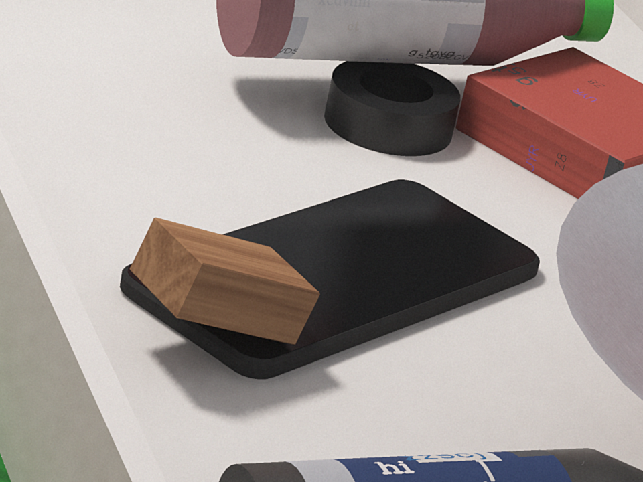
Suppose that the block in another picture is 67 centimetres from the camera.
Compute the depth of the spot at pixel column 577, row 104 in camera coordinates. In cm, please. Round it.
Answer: roughly 104 centimetres
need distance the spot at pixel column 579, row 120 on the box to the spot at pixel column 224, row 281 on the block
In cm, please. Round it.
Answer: roughly 25 centimetres
